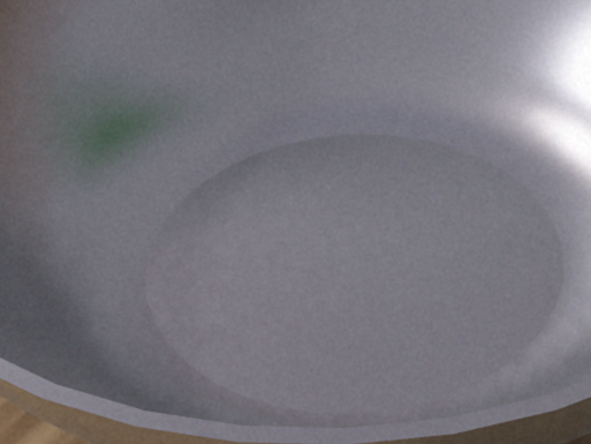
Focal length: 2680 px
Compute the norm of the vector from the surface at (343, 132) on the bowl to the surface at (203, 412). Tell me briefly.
Just about 2.8 in.
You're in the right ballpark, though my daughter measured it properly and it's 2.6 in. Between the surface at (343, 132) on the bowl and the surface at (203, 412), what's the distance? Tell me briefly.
Straight line: 2.6 in.
